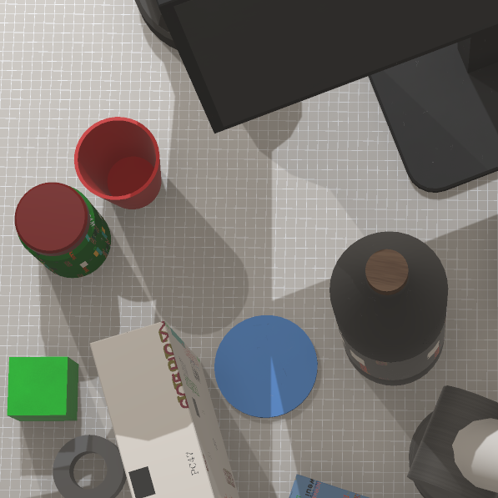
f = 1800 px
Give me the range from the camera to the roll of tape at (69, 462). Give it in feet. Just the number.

5

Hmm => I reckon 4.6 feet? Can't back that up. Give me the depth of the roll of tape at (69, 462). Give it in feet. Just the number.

5

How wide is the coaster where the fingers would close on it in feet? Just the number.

0.3

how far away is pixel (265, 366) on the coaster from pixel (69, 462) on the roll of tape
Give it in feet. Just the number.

0.6

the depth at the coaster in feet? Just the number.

5.1

